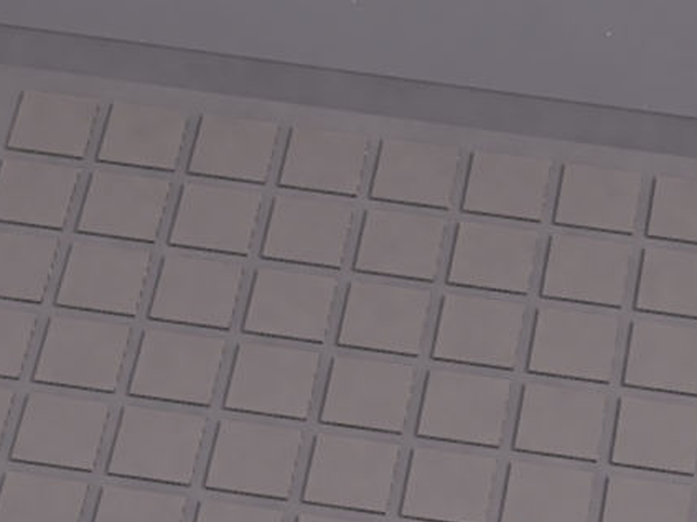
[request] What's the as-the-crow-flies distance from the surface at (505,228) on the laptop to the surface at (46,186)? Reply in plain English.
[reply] Estimated: 3.7 inches.
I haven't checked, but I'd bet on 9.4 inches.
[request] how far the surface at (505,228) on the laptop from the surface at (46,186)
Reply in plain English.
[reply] 3.7 inches or so.
